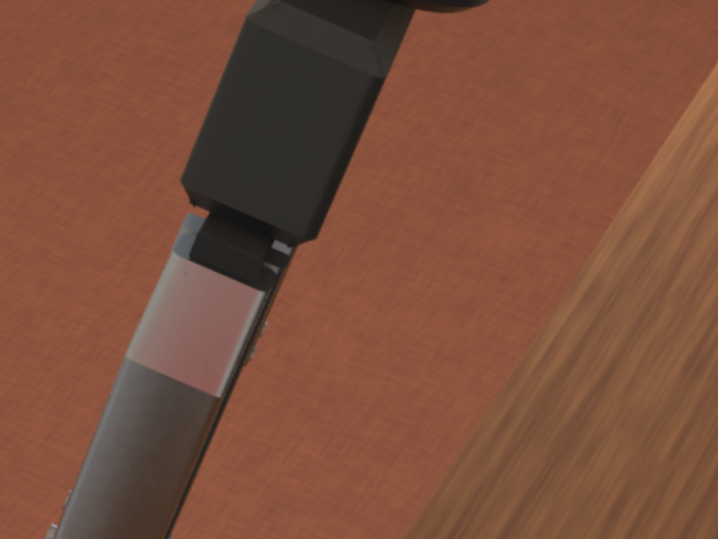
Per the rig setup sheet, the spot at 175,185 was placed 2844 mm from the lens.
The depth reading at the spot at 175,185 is 2844 mm.
